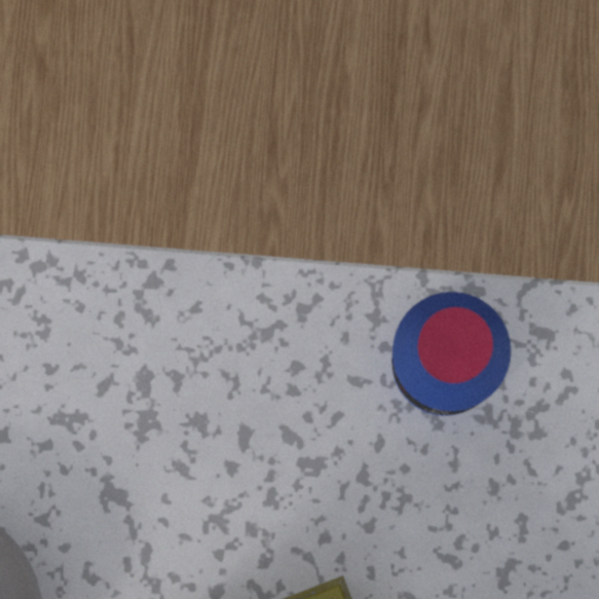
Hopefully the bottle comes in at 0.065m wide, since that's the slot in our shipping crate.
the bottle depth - 0.603m
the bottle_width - 0.05m
